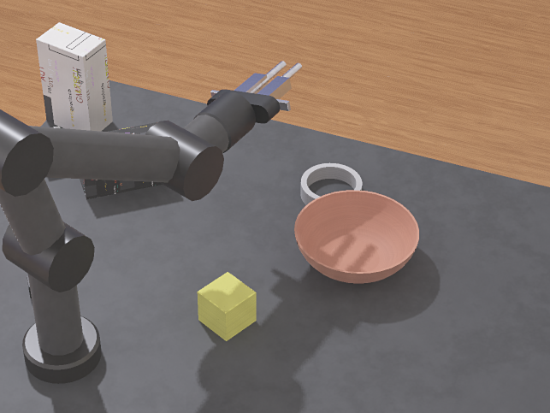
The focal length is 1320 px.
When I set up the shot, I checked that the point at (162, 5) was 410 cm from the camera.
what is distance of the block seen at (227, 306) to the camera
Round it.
~195 cm
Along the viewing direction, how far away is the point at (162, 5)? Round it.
410 cm
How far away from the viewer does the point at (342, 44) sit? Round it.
~395 cm
